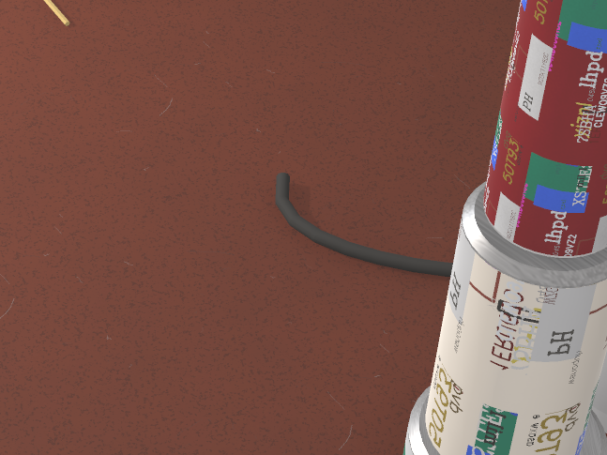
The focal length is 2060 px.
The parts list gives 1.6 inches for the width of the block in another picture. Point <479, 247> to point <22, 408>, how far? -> In the real scene, point <479, 247> and point <22, 408> are separated by 9.4 inches, point to point.
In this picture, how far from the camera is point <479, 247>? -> Point <479, 247> is at a depth of 30.7 inches.
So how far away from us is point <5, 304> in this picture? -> Relative to the camera, point <5, 304> sits at a depth of 37.5 inches.
